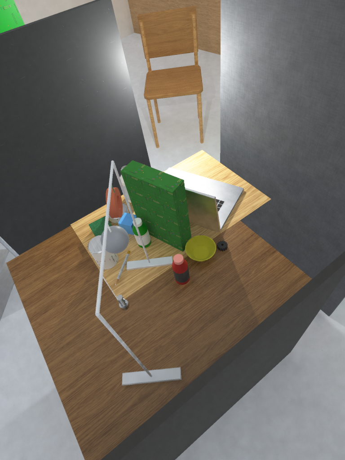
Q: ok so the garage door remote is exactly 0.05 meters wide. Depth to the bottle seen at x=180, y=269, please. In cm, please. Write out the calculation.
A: Actual span: about 4.6 cm
Edge pixels: (173, 271), (188, 267)
Span in the image = sqrt((188 - 173)^2 + (271 - 267)^2) = 16 px
Focal length: about 290 px
Depth = focal length * actual span / span in the image = 290 * 4.6 / 16 = 83.4 cm
